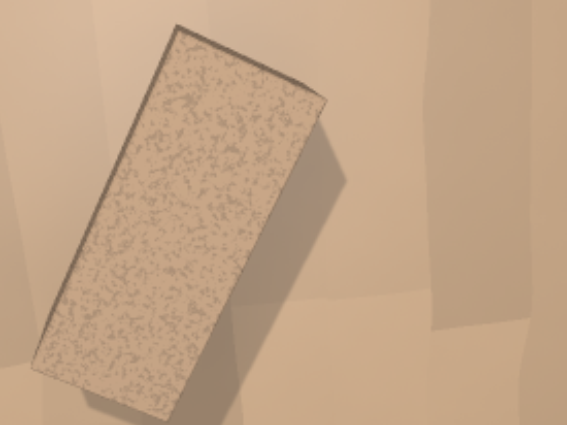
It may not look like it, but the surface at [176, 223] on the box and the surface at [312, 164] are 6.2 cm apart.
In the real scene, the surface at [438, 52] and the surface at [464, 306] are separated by 8.5 cm, point to point.
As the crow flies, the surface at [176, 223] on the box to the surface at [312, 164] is 6.2 cm.
